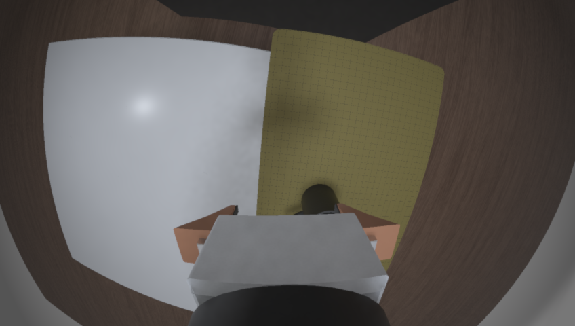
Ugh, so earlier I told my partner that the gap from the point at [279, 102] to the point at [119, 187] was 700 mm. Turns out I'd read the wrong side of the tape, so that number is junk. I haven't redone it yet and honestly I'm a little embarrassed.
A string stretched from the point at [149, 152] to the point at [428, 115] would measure 547 mm.
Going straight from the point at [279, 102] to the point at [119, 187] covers 397 mm.
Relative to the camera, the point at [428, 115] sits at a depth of 366 mm.
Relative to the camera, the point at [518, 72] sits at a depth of 1033 mm.
